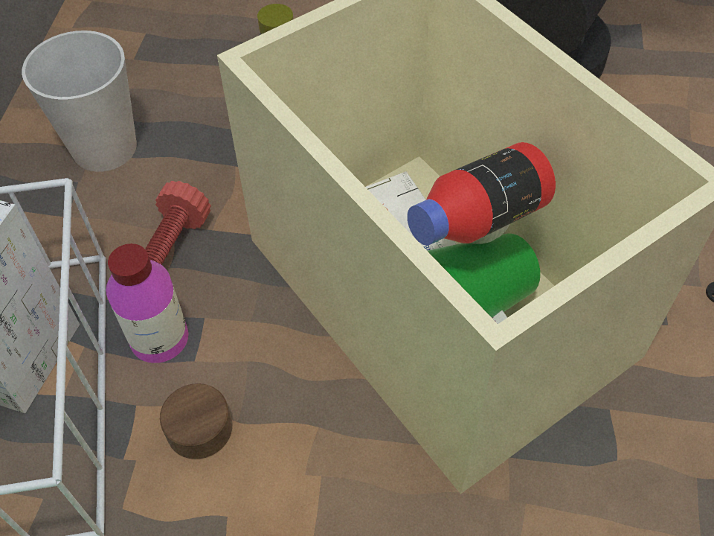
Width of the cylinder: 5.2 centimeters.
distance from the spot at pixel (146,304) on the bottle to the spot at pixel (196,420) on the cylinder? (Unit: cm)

Approximately 9.8 centimeters.

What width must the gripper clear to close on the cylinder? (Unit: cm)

5.2 centimeters.

